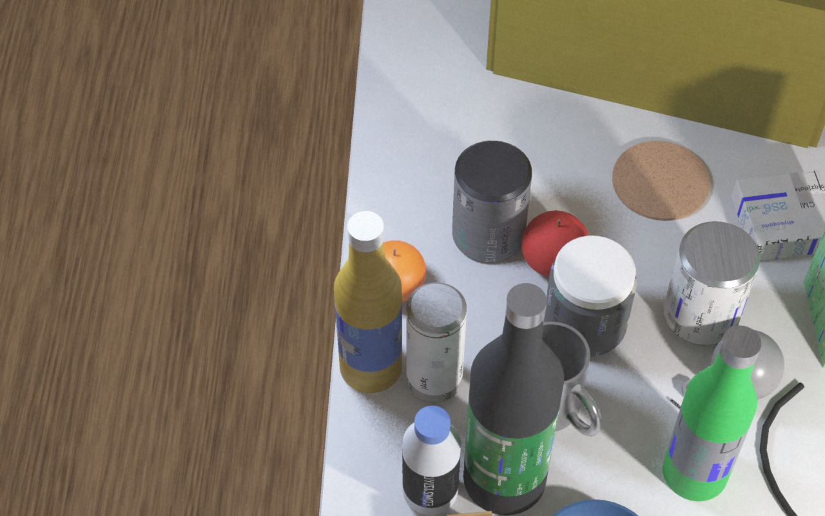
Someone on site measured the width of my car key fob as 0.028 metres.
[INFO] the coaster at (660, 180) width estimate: 0.101 metres
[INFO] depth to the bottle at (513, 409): 1.192 metres
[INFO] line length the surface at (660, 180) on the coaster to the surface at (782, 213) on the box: 0.129 metres
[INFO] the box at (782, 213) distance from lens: 1.501 metres
